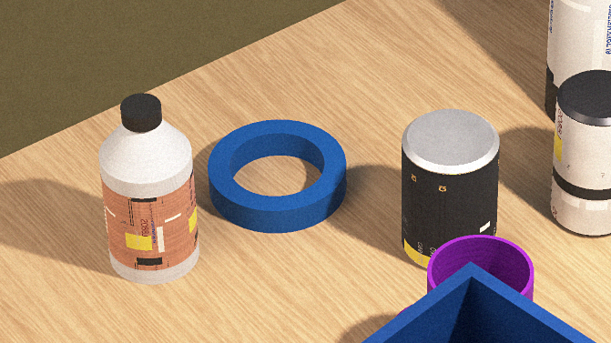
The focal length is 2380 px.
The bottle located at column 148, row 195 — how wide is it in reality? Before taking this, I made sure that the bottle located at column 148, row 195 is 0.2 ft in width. 0.2 ft
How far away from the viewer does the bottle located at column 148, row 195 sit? 5.2 ft
